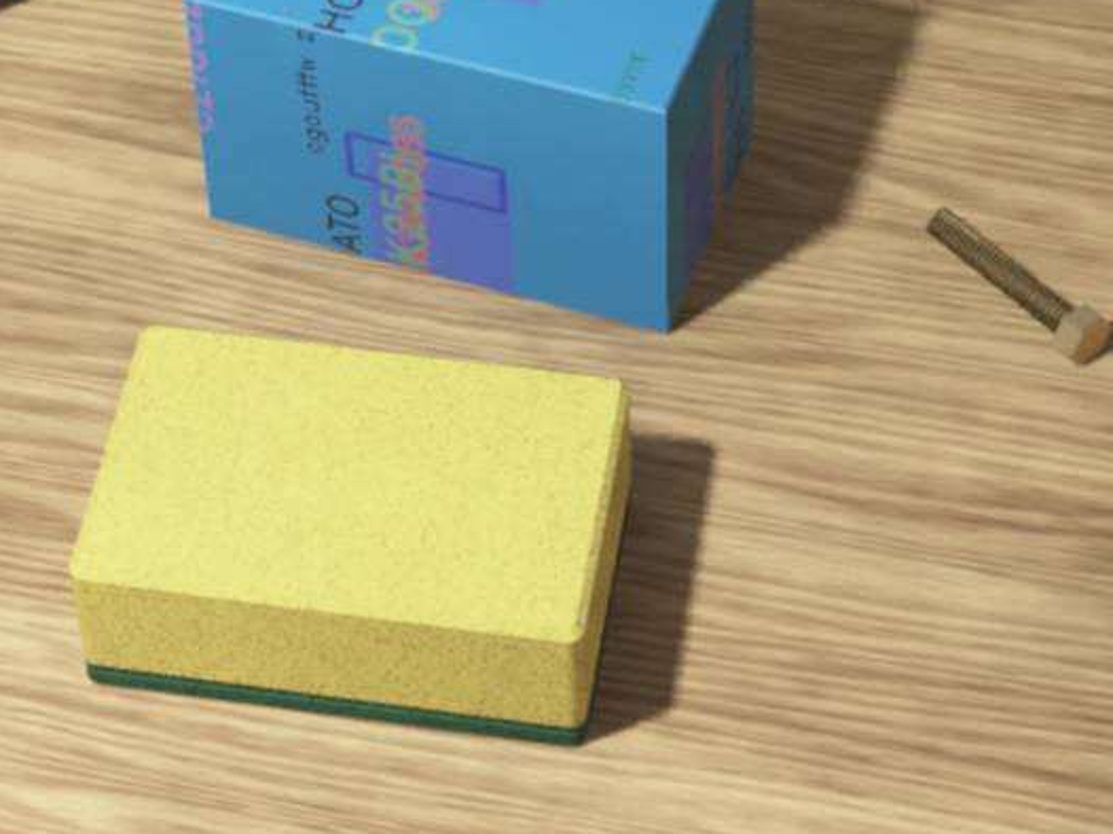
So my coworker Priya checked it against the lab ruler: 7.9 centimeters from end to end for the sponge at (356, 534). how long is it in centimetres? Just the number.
7.9
